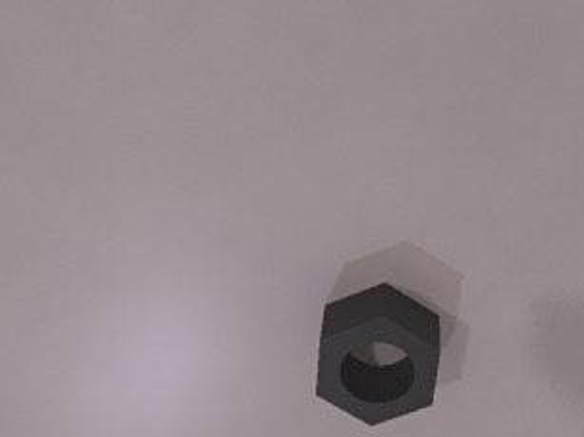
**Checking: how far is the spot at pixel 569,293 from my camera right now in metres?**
0.217 metres

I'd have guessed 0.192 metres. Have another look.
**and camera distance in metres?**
0.217 metres

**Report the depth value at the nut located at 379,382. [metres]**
0.226 metres

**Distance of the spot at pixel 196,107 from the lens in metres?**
0.206 metres

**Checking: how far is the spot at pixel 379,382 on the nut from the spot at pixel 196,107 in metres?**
0.073 metres

